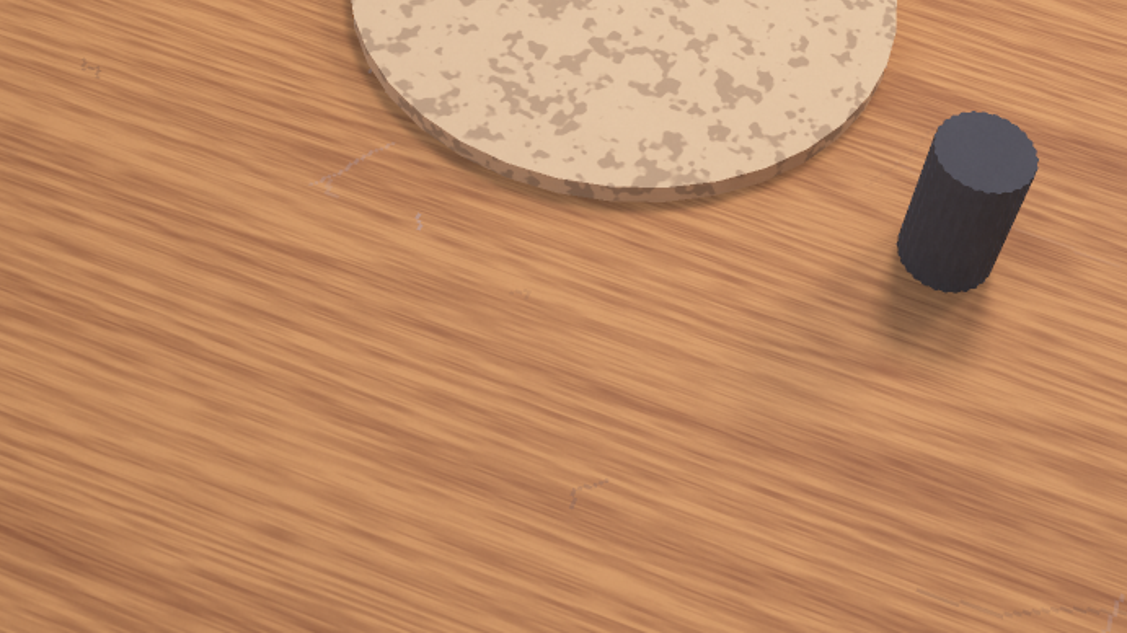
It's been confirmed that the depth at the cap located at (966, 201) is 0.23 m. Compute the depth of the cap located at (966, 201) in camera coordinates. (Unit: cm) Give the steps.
Distance ≈ 23.0 cm (from the question)
Answer: 23.0 cm
